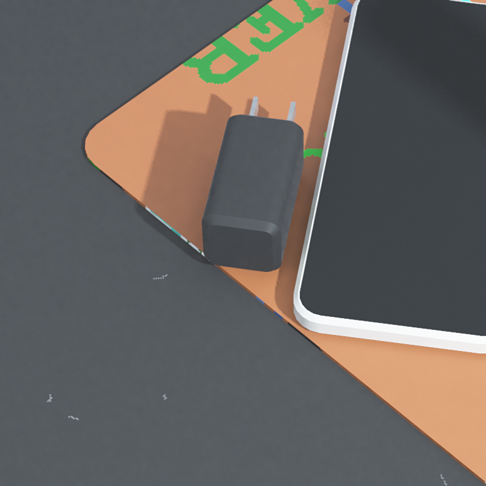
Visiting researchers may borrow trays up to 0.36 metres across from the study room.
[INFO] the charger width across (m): 0.027
